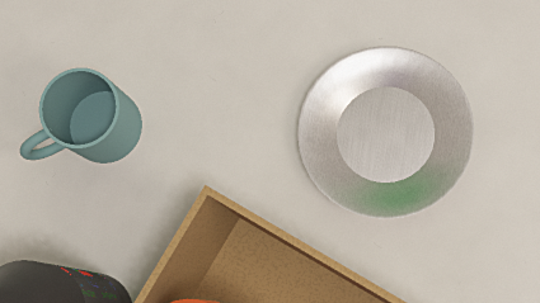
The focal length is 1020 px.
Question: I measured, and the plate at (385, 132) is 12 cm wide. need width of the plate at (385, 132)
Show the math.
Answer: Real span = 12.0 cm (from the question)
No estimate is needed, so the answer is 12.0 cm.
